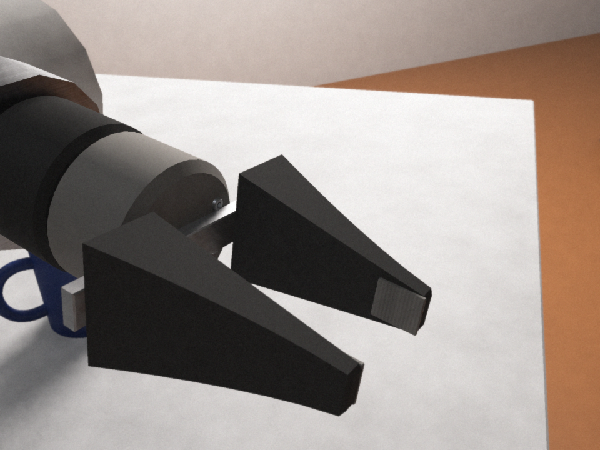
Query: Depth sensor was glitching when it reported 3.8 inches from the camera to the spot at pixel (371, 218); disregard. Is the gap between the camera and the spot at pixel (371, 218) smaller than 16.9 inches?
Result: no
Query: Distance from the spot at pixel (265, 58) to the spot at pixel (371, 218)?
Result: ~106.8 inches
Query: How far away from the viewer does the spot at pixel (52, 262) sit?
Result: ~9.4 inches
